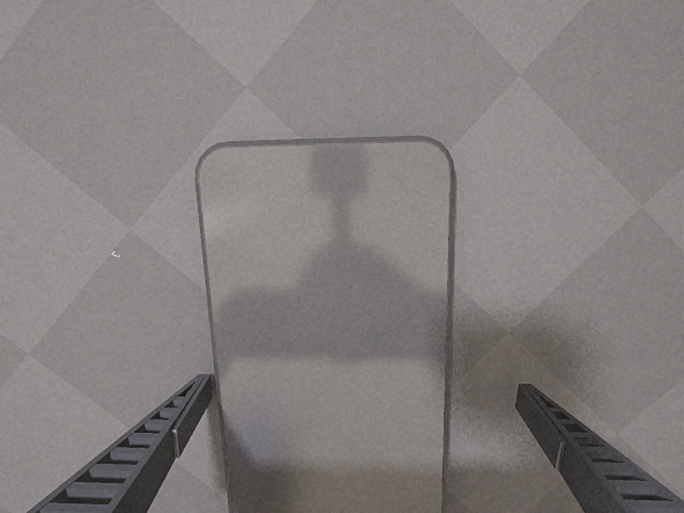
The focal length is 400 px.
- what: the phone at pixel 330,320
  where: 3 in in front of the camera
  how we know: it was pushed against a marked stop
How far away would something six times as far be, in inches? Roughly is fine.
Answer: It works out to 18 in.
